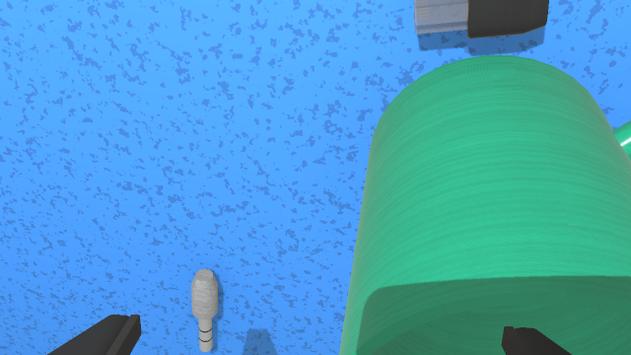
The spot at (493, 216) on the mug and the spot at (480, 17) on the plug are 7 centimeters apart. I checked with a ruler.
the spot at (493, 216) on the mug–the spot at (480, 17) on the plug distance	7 centimeters
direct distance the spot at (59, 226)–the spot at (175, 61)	11 centimeters
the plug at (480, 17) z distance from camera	15 centimeters
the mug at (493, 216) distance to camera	10 centimeters
